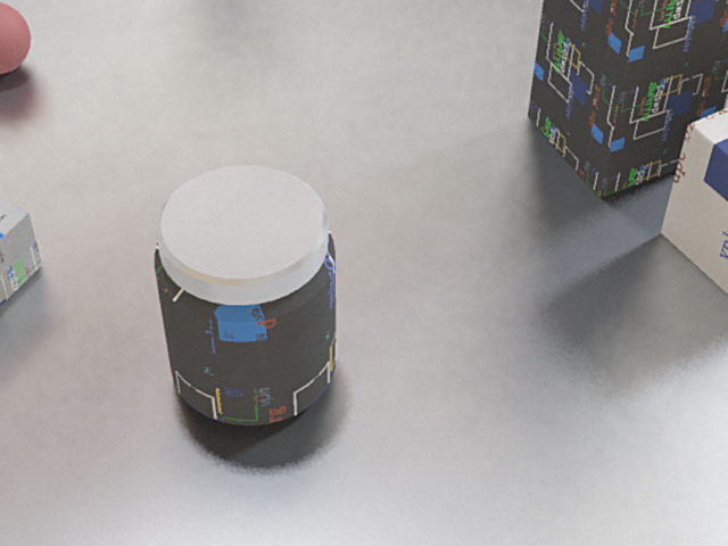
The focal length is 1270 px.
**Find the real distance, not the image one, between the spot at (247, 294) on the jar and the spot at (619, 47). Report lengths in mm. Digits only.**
227

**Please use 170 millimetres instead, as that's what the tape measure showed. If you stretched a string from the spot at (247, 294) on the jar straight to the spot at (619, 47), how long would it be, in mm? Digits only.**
170

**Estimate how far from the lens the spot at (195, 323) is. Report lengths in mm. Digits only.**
382

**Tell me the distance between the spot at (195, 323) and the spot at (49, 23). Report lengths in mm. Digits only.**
243

